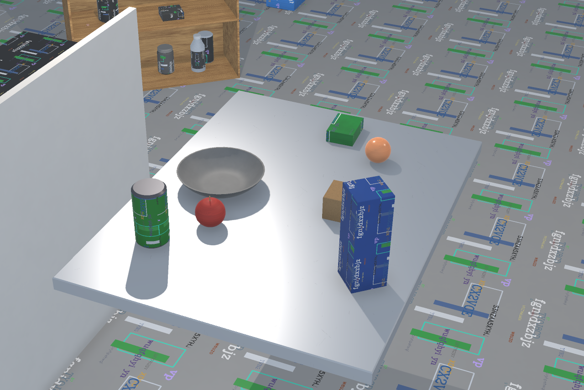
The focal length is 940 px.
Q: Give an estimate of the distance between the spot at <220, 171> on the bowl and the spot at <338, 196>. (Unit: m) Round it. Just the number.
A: 0.3
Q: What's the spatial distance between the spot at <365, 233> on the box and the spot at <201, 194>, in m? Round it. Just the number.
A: 0.4
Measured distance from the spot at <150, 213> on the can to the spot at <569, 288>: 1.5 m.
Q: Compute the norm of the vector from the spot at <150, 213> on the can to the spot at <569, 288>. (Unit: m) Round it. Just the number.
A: 1.5
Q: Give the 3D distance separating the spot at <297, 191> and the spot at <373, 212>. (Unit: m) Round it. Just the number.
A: 0.4
